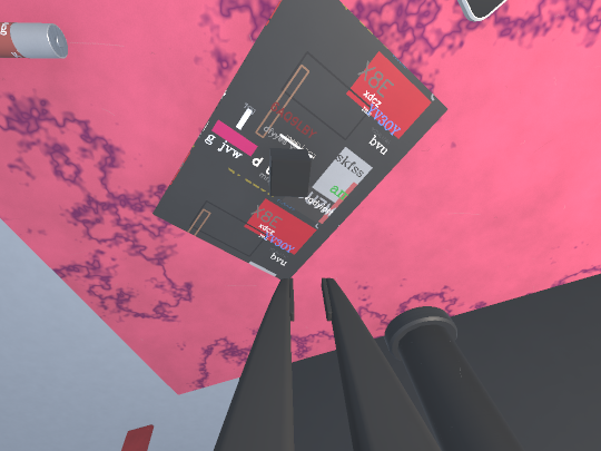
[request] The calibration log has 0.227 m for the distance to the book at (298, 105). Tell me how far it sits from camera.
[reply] 0.227 m
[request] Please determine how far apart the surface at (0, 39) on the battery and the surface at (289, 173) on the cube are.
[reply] 0.218 m
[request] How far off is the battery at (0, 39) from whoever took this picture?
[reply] 0.193 m
